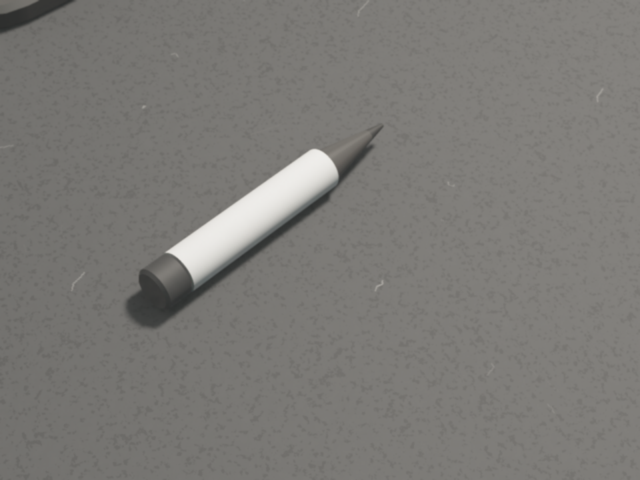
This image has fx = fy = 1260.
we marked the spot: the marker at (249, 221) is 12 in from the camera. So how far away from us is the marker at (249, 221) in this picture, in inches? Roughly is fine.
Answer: 12
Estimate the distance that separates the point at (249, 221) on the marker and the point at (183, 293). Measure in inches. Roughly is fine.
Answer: 1
